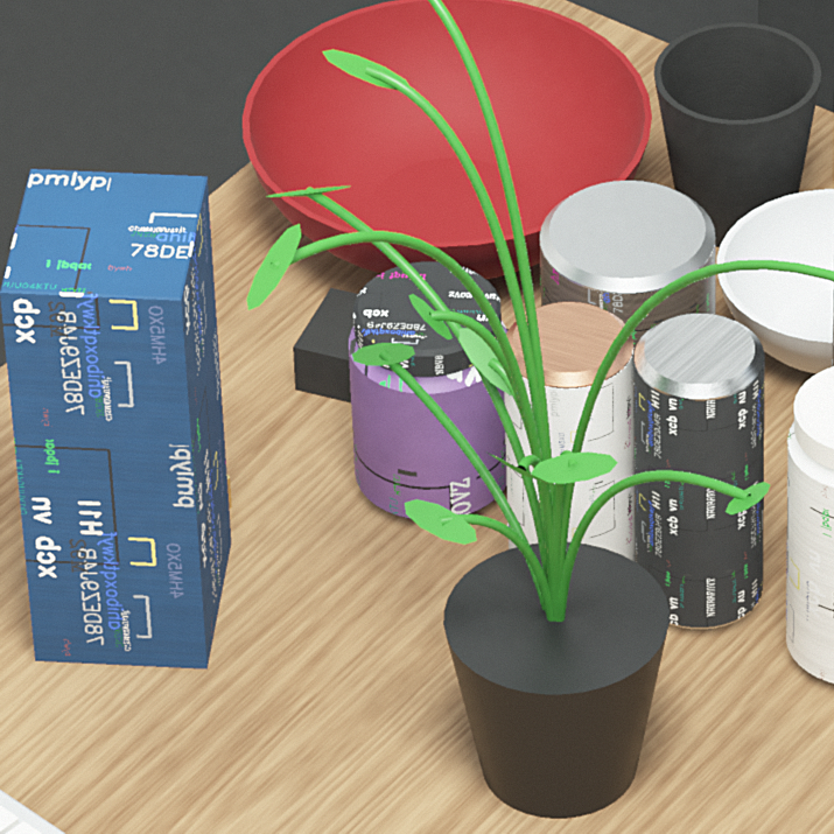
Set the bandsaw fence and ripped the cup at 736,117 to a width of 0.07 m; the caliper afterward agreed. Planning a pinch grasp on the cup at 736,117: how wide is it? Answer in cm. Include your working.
Real span = 7.0 cm (as stated)
There's nothing to calculate: the width is 7.0 cm.
